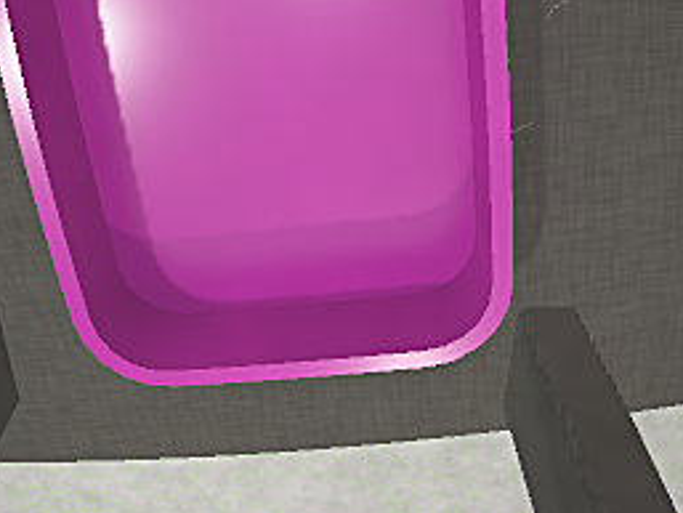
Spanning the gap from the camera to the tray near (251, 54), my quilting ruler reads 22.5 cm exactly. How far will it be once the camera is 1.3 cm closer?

21.2 cm.

